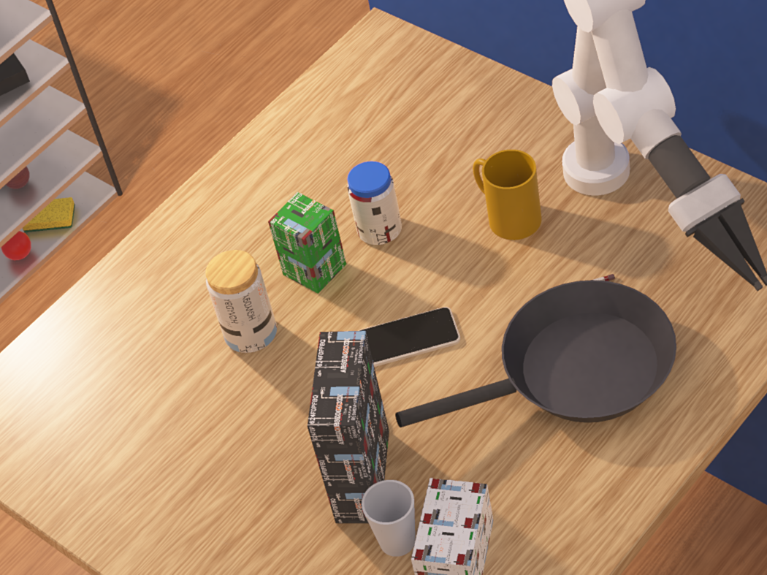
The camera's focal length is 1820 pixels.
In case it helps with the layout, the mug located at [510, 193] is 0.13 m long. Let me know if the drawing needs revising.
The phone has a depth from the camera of 2.54 m.
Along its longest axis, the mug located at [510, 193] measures 0.13 m.
